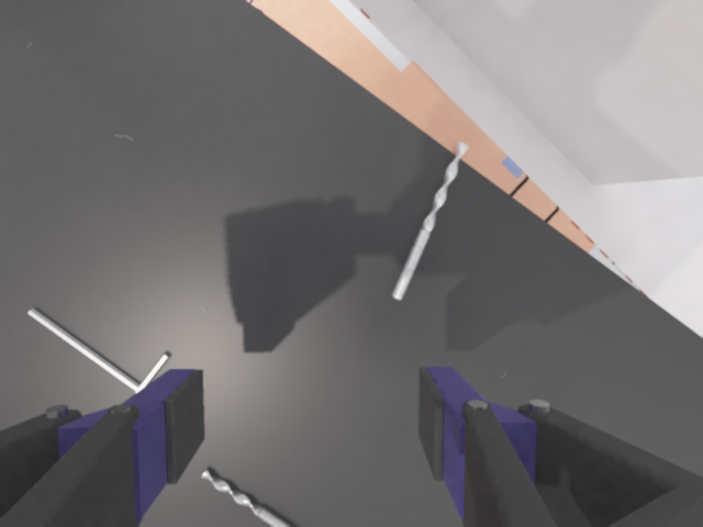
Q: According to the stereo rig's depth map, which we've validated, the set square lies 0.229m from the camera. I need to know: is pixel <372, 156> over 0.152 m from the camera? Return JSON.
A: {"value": true}
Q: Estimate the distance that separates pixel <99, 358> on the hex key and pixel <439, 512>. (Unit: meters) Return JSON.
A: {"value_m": 0.162}
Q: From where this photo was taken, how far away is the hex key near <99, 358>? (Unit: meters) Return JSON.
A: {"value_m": 0.194}
